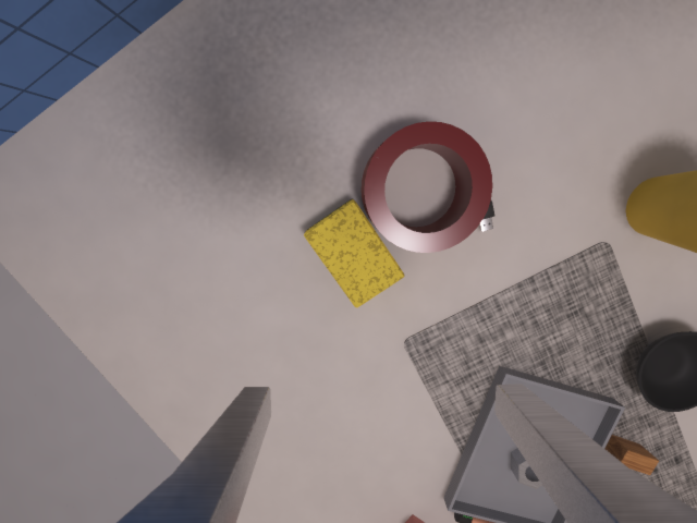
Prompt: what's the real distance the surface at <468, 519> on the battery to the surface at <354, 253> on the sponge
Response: 13.5 in

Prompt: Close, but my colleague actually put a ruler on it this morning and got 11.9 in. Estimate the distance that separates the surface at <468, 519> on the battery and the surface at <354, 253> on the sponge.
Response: 11.9 in

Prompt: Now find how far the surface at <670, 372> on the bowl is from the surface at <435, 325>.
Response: 9.3 in

